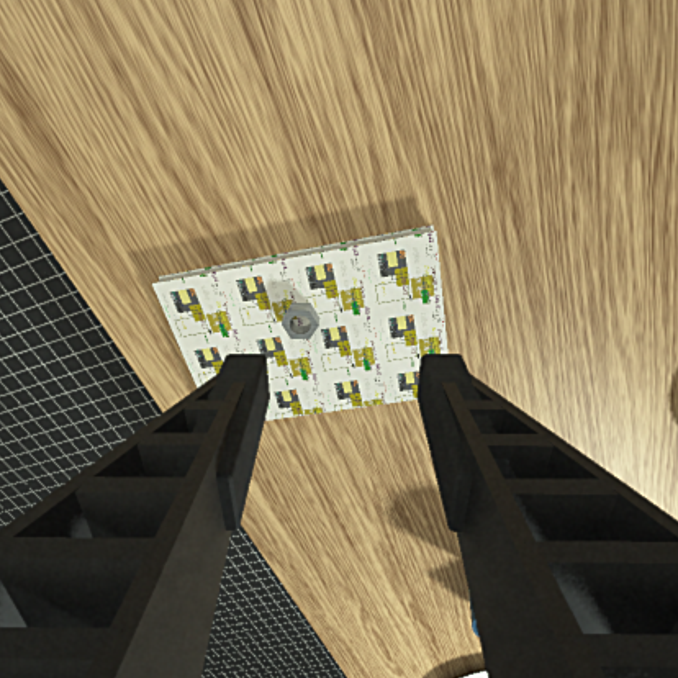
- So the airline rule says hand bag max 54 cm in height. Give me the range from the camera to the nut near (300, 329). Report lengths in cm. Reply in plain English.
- The z-distance from the camera to the nut near (300, 329) is 36.4 cm.
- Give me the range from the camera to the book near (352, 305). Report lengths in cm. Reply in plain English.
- The book near (352, 305) sits 35.9 cm from the camera.
